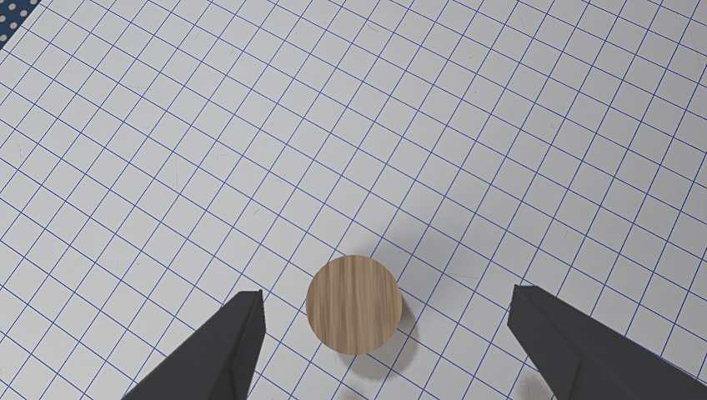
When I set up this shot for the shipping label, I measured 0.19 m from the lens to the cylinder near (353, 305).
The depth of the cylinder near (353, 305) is 0.19 m.
